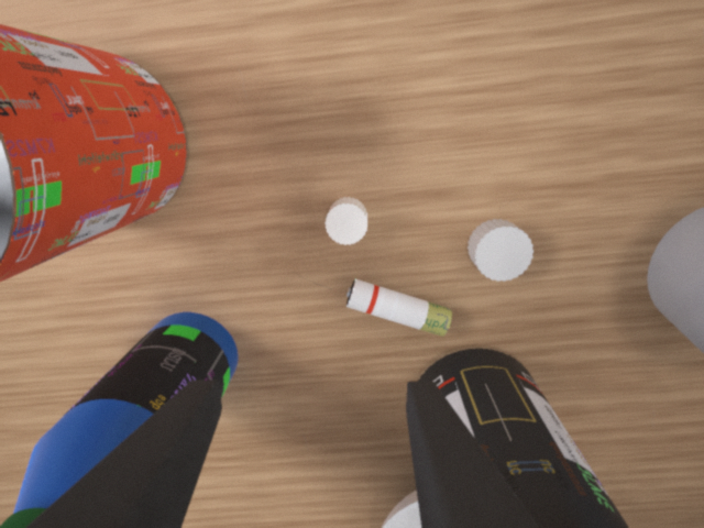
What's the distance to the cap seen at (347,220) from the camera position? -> approx. 19 cm
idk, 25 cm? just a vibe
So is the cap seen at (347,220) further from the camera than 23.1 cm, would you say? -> nope
